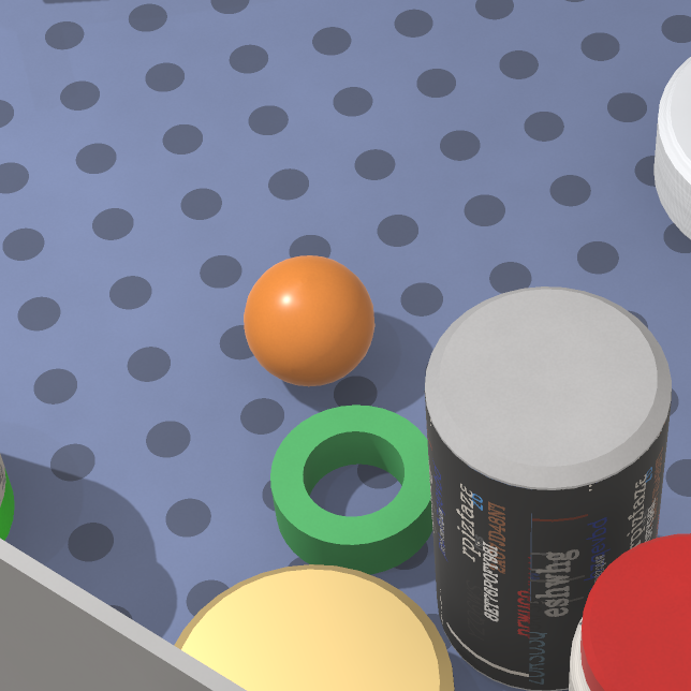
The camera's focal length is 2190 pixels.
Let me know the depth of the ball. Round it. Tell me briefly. Close to 27 in.
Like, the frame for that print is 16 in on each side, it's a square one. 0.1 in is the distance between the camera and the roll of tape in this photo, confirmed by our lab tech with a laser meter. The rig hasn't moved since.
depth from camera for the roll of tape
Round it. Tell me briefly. That 0.1 in doesn't fit this picture. I'd estimate 28 in.
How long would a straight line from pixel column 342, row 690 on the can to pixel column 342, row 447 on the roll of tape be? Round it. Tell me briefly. approx 4 in
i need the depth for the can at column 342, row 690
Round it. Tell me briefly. 25 in, roughly.
